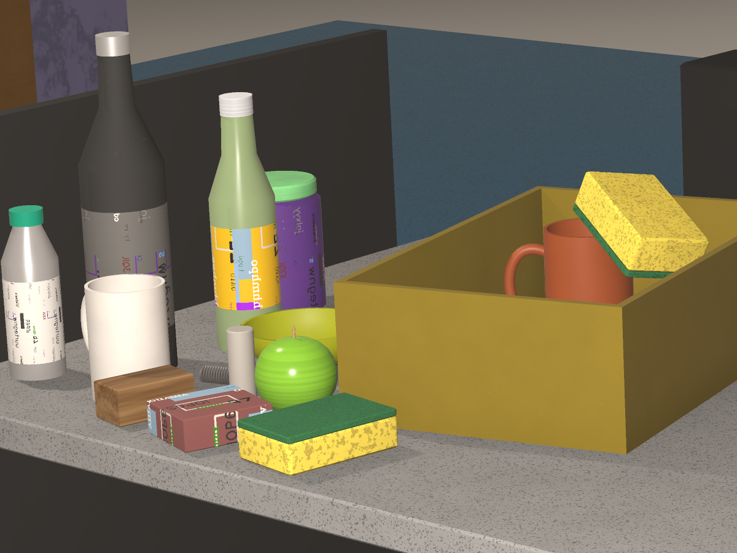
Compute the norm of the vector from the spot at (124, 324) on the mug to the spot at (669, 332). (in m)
0.47 m
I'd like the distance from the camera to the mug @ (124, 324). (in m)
2.65 m
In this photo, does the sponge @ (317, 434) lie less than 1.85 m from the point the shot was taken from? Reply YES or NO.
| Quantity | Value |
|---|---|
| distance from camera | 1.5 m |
YES
